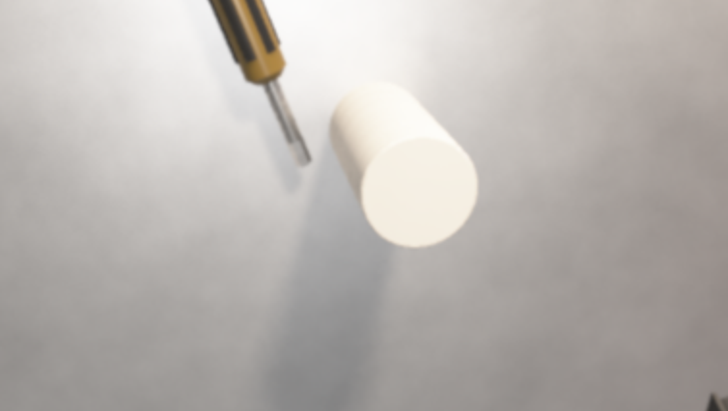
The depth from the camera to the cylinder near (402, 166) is 29.1cm.
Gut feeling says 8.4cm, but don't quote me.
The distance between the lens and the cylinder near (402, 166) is 29.1cm.
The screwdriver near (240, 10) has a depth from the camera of 33cm.
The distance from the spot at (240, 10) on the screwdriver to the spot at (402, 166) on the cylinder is 8.6cm.
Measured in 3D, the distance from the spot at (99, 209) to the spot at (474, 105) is 14.8cm.
